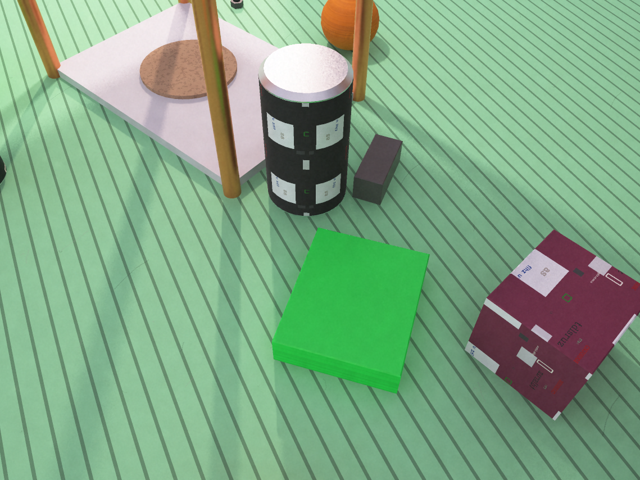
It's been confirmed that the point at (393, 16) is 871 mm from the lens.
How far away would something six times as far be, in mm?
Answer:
It works out to 5226 mm.
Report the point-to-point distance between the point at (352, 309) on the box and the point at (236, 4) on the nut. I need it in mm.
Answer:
It comes to 570 mm.
